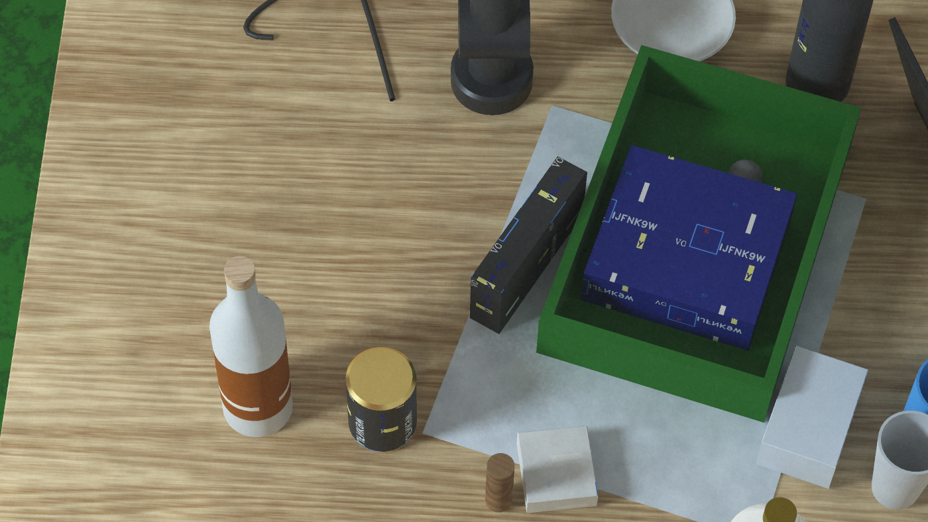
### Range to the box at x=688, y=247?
It's roughly 2.7 m from the lens.

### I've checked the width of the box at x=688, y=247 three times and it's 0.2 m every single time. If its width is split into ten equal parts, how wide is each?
That would be 0.02 m.

